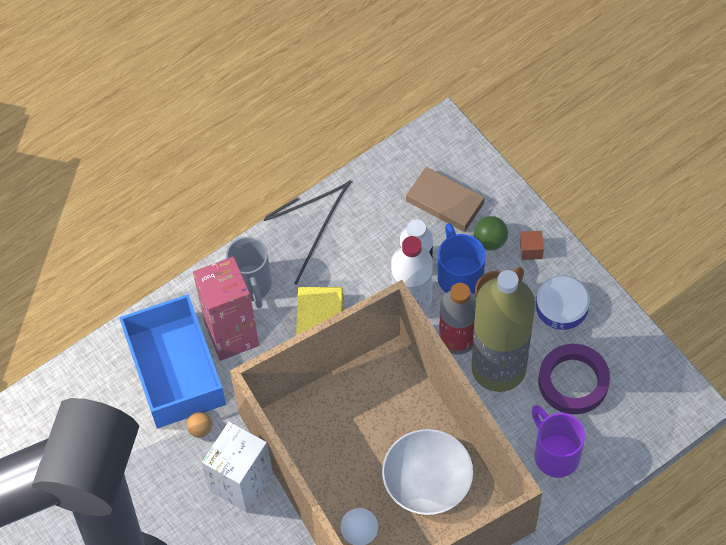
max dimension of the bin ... 0.19 meters
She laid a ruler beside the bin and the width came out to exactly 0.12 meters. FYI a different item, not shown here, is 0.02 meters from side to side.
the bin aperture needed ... 0.12 meters
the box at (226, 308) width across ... 0.08 meters
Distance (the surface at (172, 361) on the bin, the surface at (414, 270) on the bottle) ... 0.41 meters
